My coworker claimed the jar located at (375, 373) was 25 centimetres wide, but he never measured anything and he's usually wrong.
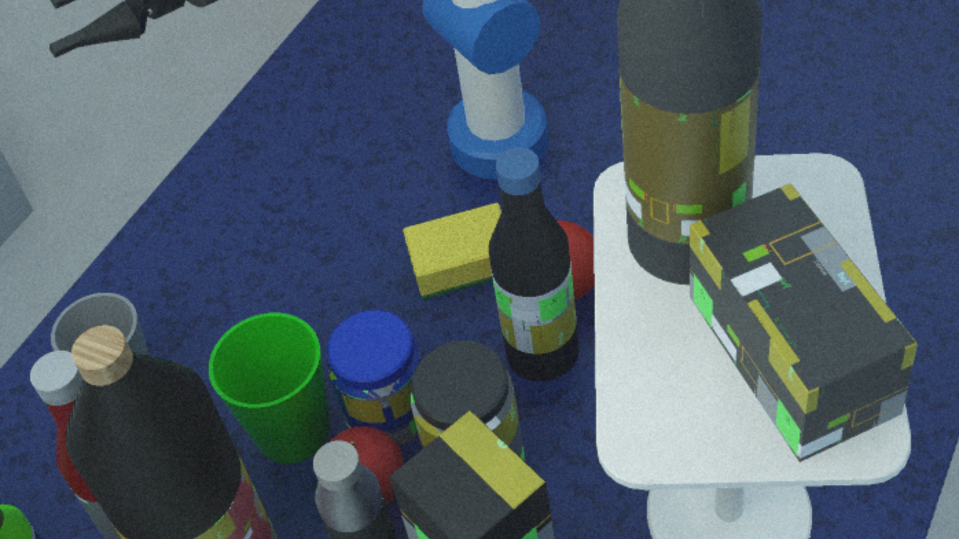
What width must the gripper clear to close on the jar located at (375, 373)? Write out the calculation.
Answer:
Distance ≈ 101.6 cm
Endpoints: (330, 378), (411, 378)
Size in pixels = 411 − 330 = 81 px
Focal length ≈ 1370 px
Real size = distance × size in pixels ÷ focal length = 101.6 × 81 ÷ 1370 = 6.0 cm
